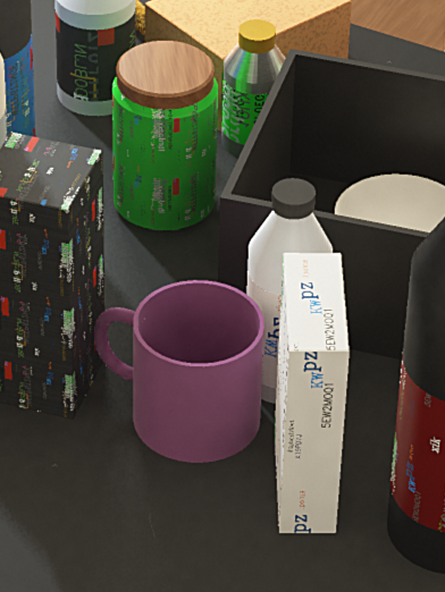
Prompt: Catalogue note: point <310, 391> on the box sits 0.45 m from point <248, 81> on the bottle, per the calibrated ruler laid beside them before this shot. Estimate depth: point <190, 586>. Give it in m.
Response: 1.64

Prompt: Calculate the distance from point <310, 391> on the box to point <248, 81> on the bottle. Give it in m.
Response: 0.45

